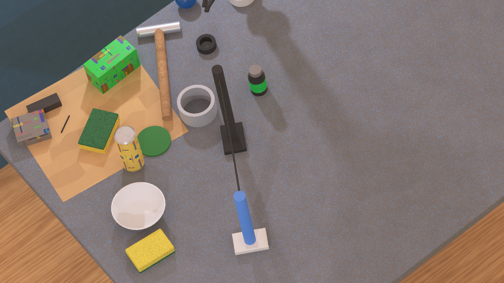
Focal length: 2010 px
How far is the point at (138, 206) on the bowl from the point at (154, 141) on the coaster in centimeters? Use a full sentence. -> Between the point at (138, 206) on the bowl and the point at (154, 141) on the coaster, the distance is 18 cm.
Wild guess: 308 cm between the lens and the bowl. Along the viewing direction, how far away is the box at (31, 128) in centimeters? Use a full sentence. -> The distance from the camera to the box at (31, 128) is 495 cm.
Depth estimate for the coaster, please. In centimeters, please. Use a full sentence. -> The coaster has a depth from the camera of 491 cm.
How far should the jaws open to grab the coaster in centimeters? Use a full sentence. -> The span of the coaster from edge to edge is 8 cm.
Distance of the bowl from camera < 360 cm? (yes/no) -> no
